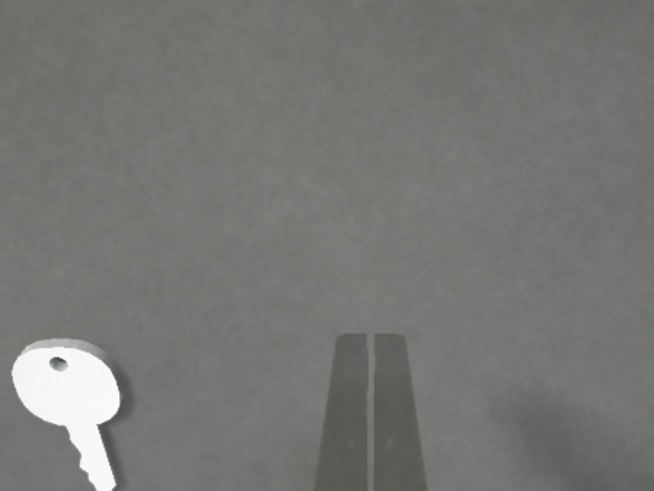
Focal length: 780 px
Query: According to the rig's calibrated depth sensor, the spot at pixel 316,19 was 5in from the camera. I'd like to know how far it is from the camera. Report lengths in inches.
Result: Based on your figure, 5in.
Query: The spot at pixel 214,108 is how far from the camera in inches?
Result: It's 5.4in away.
